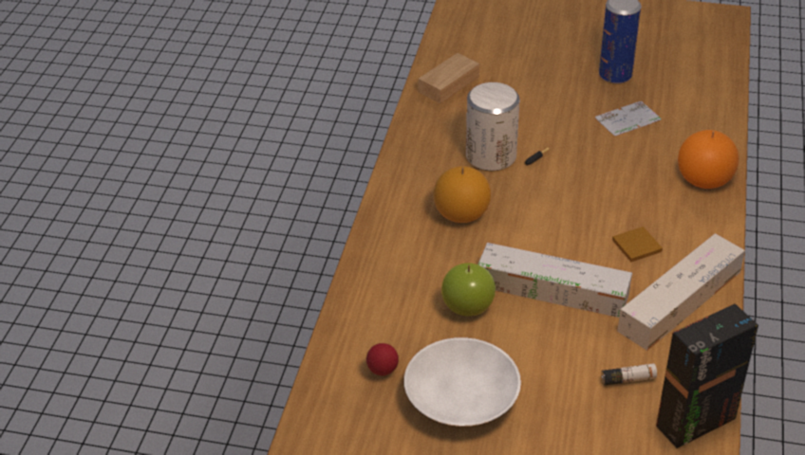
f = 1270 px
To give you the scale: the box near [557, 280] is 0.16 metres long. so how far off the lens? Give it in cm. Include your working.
Physical size ≈ 16.0 cm (your figure)
Edge pixels: (478, 264), (628, 295)
Apparent size = √((628 - 478)² + (295 - 264)²) = 153 px
Distance = focal length · physical size / apparent size = 1270 · 16.0 / 153 = 132.8 cm
